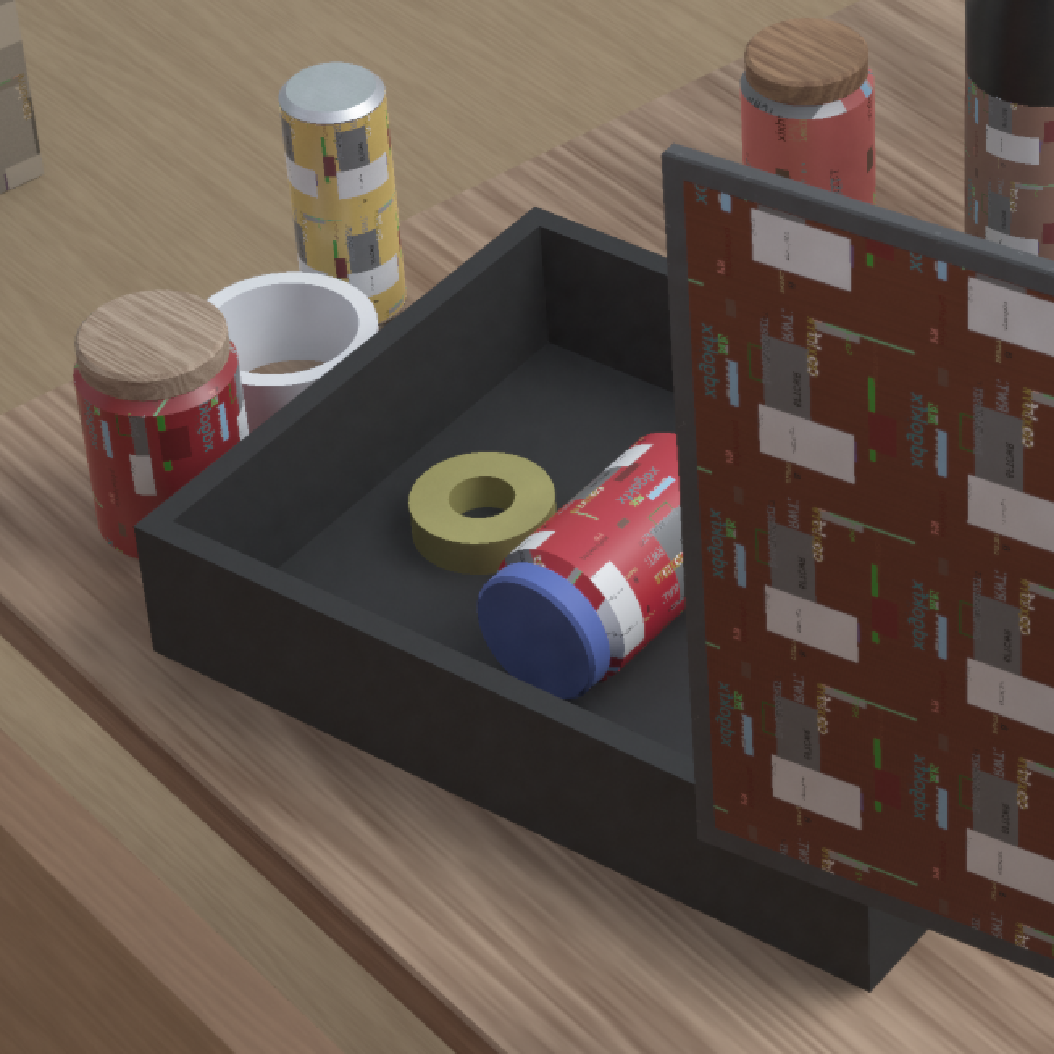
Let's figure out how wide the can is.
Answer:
Something like 0.05 meters.
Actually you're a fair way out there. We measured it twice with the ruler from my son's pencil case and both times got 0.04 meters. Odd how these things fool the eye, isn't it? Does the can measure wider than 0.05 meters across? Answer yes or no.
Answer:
No
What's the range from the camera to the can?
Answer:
Depth: 1.58 meters.
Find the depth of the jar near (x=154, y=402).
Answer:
That's 1.47 meters.
